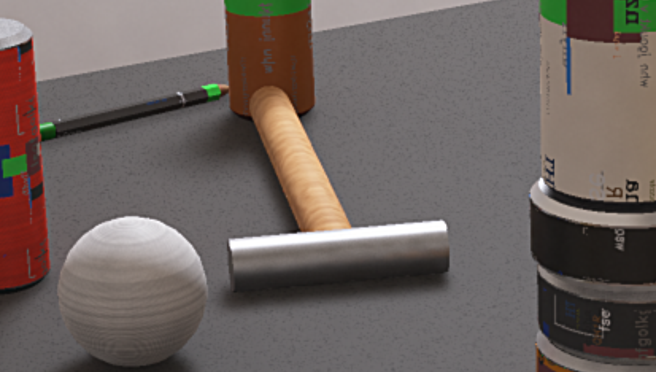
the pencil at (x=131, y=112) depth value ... 153 cm
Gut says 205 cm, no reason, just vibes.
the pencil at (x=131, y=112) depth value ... 153 cm
